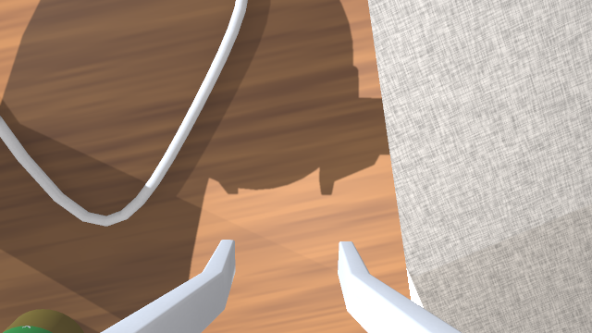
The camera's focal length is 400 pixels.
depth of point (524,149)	1073 mm
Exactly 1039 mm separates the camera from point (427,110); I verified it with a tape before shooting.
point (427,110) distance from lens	1039 mm
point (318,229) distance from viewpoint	220 mm
